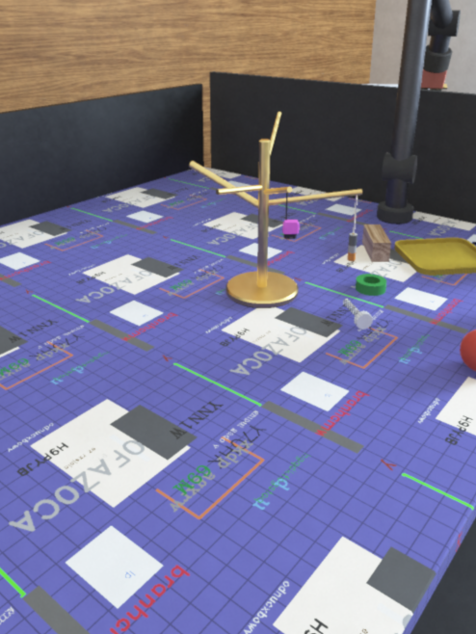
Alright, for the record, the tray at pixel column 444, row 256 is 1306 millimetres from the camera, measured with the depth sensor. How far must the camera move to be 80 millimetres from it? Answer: 1226 millimetres
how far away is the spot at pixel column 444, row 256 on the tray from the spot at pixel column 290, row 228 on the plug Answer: around 470 millimetres
